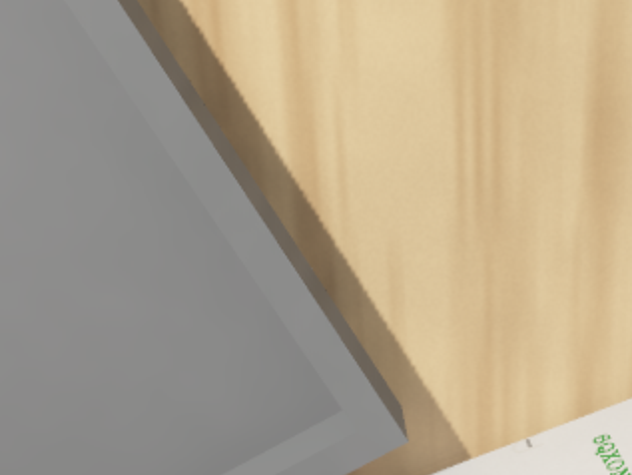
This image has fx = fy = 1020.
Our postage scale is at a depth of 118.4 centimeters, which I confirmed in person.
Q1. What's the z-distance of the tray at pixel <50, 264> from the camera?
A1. It's about 17.2 centimeters away.

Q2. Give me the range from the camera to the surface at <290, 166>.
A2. About 17 centimeters from the camera.

